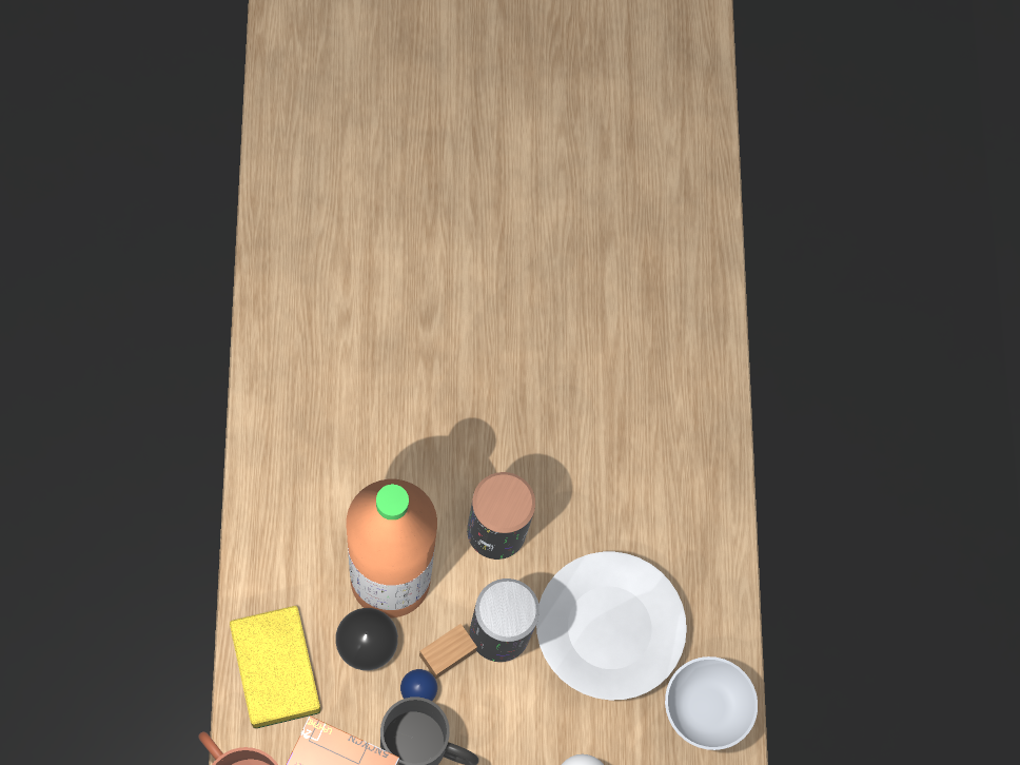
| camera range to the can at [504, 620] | 1.69 meters |
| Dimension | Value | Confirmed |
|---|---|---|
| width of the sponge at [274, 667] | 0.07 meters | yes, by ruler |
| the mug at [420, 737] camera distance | 1.68 meters |
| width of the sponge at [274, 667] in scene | 0.07 meters |
